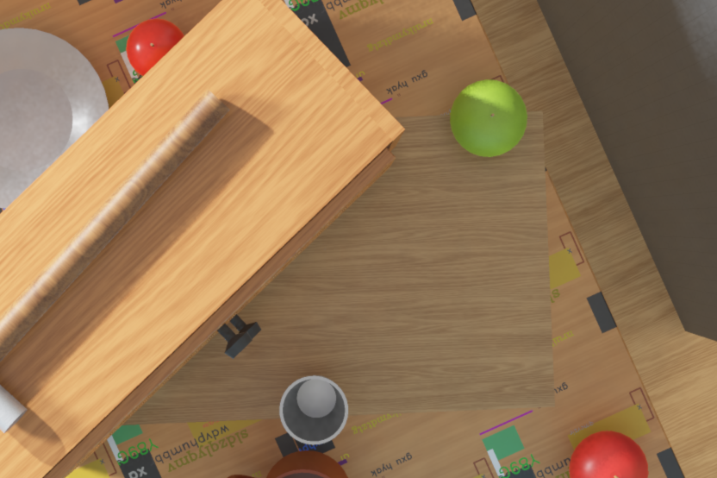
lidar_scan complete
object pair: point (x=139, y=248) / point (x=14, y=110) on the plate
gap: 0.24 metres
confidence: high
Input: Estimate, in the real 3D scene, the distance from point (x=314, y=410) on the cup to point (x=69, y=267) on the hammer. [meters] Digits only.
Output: 0.269
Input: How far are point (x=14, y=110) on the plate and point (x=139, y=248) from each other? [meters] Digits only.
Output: 0.24
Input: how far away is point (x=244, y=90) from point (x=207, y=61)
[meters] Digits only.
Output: 0.029
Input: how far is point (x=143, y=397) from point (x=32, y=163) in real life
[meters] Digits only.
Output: 0.253
